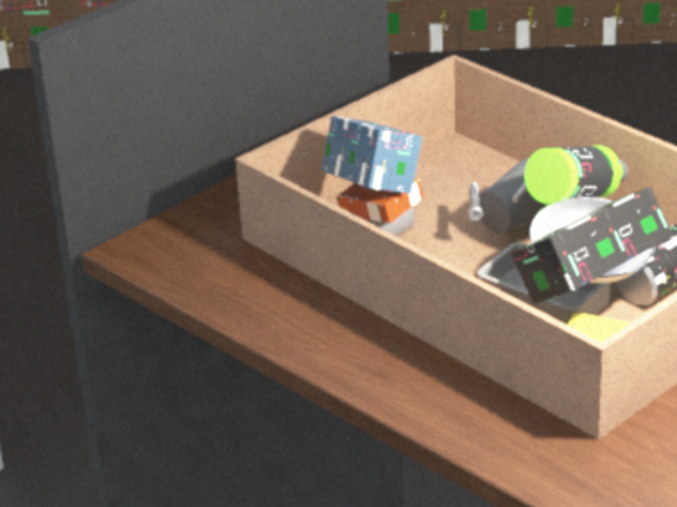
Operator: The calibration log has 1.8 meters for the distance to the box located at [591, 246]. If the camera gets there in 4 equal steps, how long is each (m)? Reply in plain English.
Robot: That comes to 0.45 meters.
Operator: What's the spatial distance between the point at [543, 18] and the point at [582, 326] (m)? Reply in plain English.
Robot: The direct distance between the point at [543, 18] and the point at [582, 326] works out to 2.73 meters.
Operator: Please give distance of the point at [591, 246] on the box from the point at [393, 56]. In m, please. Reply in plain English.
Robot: A string stretched from the point at [591, 246] on the box to the point at [393, 56] would measure 2.79 meters.
